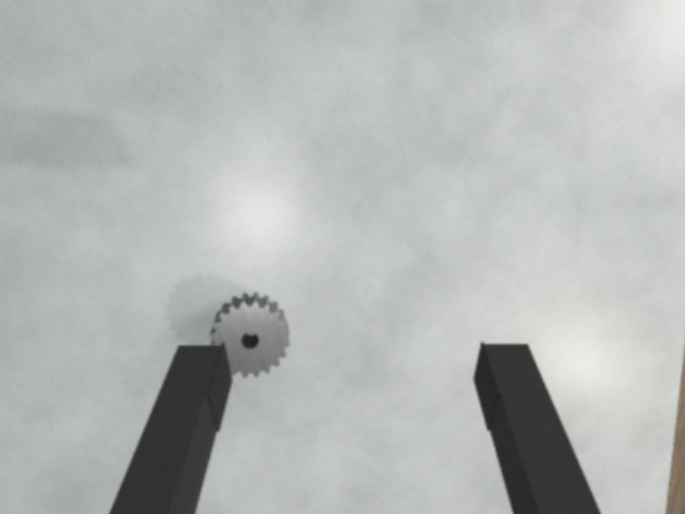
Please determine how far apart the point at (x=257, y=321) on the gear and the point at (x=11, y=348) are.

0.129 meters

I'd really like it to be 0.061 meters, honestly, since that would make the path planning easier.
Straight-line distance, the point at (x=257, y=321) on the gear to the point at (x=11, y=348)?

0.129 meters

